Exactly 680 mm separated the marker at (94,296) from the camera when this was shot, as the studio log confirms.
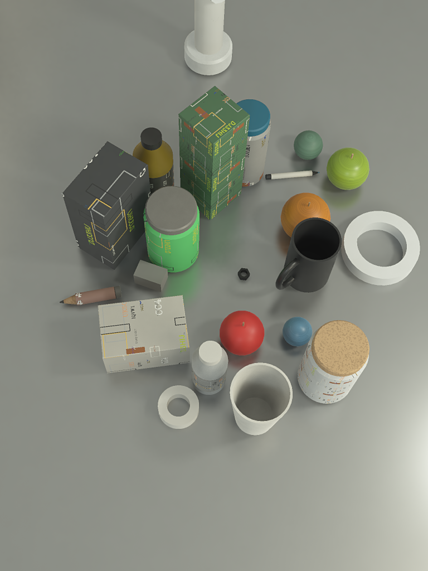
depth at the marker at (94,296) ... 680 mm
